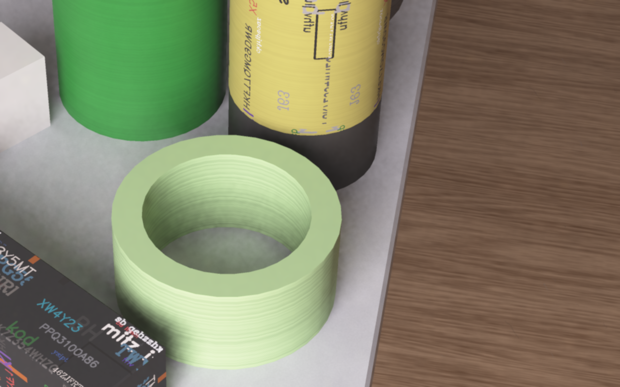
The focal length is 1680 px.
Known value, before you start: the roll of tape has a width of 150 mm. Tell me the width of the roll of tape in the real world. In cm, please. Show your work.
True span ≈ 15.0 cm (given)
So the width is 15.0 cm.
